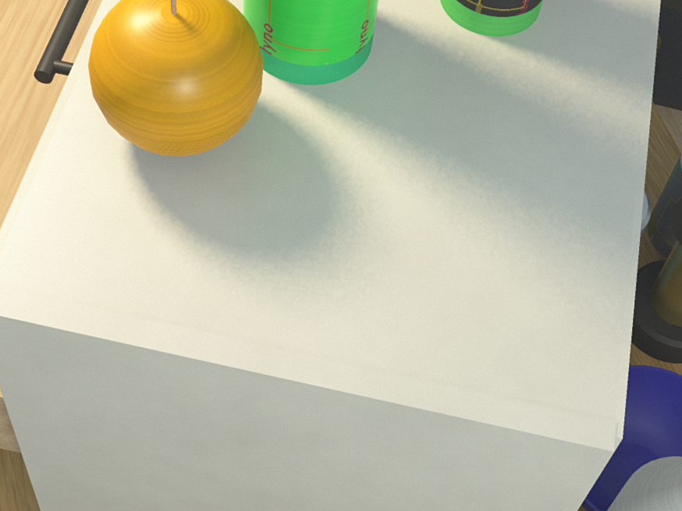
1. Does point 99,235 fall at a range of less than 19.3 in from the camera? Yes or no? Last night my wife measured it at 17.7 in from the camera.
Yes
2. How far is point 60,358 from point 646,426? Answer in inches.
18.6 in
